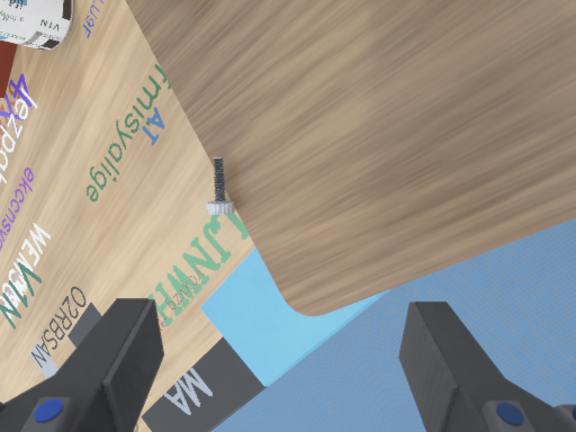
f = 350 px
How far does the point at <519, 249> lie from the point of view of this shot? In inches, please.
Around 30 inches.
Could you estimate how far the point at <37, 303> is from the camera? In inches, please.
Around 11 inches.
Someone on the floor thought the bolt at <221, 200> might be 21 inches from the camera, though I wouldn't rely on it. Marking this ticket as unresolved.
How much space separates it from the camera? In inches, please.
Around 7 inches.
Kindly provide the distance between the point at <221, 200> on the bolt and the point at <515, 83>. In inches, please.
Around 5 inches.
